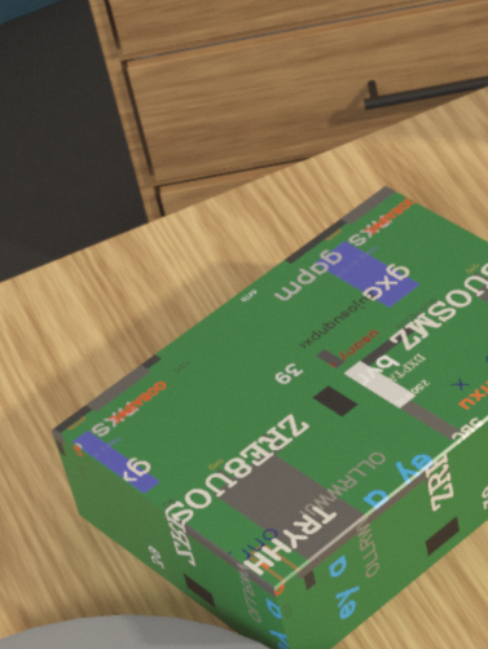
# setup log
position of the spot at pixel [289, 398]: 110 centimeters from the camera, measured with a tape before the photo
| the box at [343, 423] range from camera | 108.2 centimeters |
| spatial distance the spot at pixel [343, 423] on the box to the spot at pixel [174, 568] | 9.9 centimeters |
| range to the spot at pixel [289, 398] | 110 centimeters |
